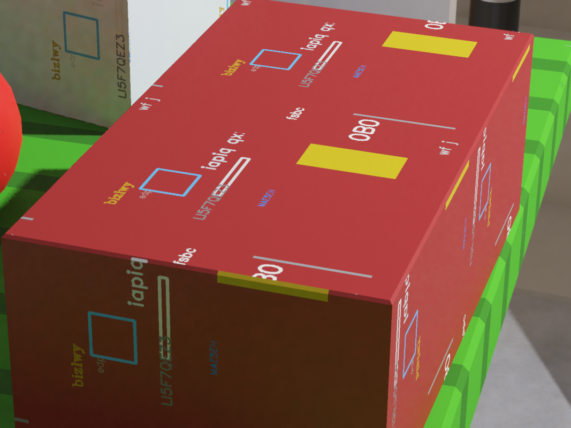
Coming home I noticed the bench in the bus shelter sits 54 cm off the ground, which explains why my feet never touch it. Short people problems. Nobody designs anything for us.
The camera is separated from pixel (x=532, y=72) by 67.8 cm.
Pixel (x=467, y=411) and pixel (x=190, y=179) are 11.4 cm apart.
